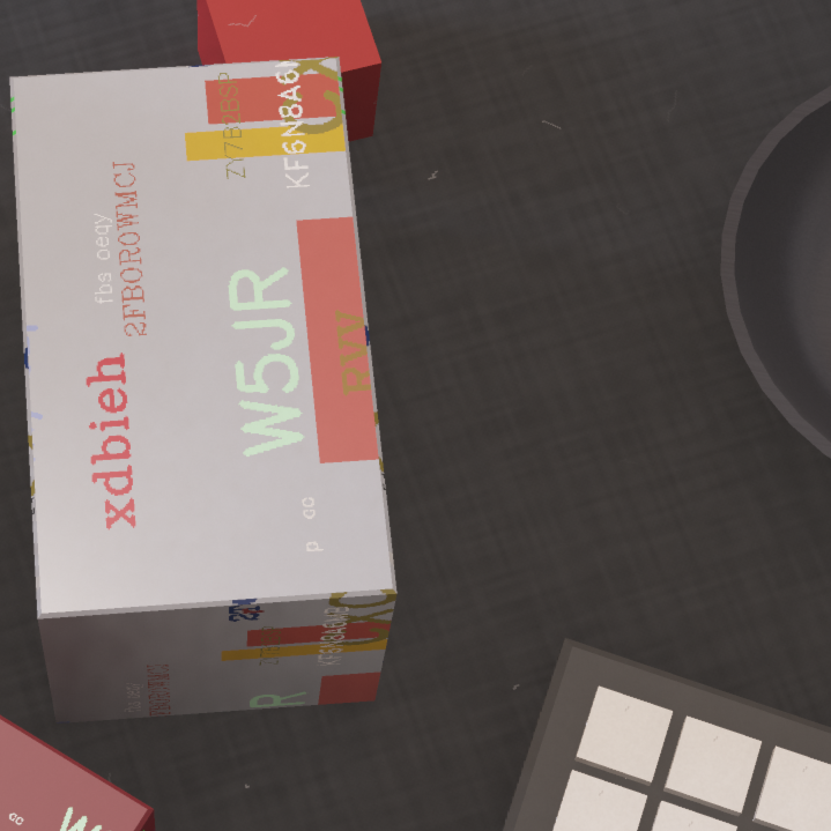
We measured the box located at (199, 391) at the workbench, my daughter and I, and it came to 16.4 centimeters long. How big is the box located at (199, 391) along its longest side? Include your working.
Physical size ≈ 16.4 cm (from the question)
No estimate is needed, so the answer is 16.4 cm.
